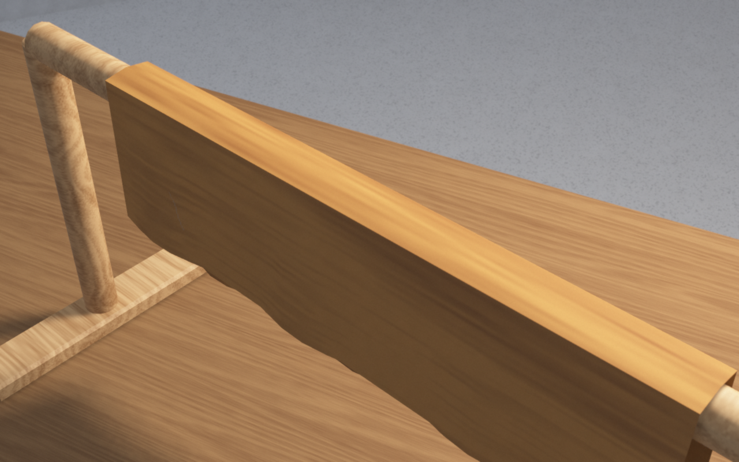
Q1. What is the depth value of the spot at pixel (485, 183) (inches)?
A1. The camera is separated from the spot at pixel (485, 183) by 28.2 in.

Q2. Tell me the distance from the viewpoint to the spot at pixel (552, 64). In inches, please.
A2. The z-distance from the camera to the spot at pixel (552, 64) is 97.5 in.

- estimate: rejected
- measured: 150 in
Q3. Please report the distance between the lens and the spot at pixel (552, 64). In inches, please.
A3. The distance between the lens and the spot at pixel (552, 64) is 150 in.

